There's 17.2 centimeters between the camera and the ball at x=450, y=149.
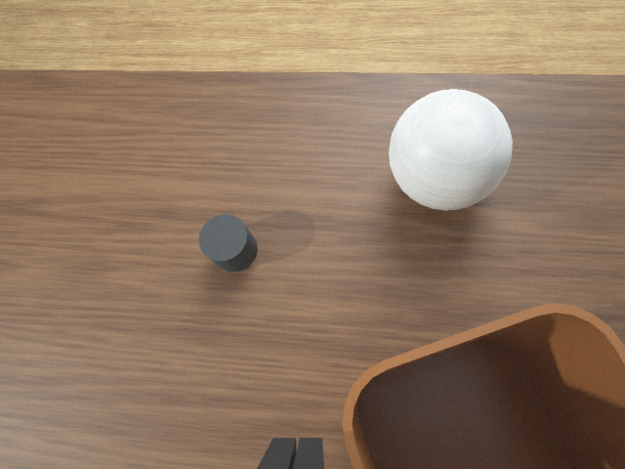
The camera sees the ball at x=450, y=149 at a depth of 17.2 centimeters.
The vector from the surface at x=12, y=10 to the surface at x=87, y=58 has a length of 38.2 centimeters.
